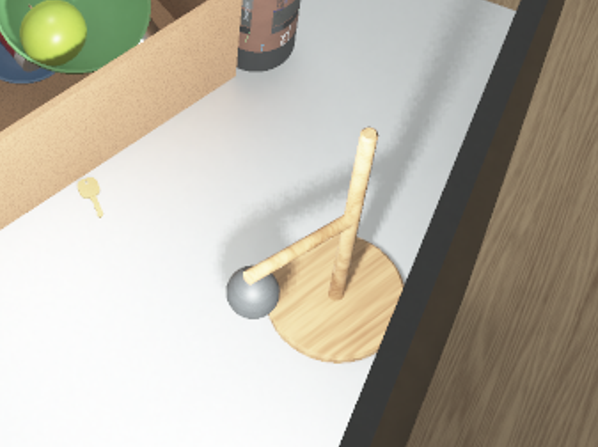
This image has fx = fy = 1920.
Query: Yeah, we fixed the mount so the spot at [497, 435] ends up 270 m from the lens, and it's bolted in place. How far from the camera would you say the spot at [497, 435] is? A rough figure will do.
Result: It looks closer to 267cm, so I'd double-check that 270 m.
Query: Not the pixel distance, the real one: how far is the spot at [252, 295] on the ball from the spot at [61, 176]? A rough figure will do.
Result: About 32cm apart.
